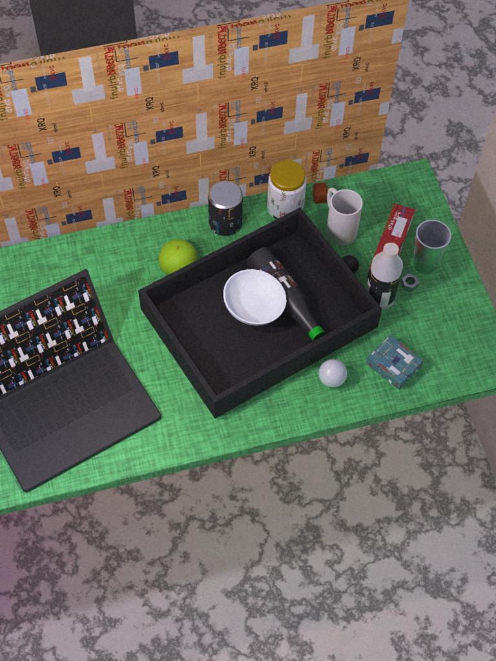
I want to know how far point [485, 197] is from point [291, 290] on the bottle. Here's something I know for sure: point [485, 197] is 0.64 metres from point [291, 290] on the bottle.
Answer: 0.64 metres
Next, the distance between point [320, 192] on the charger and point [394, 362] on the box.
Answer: about 0.44 metres
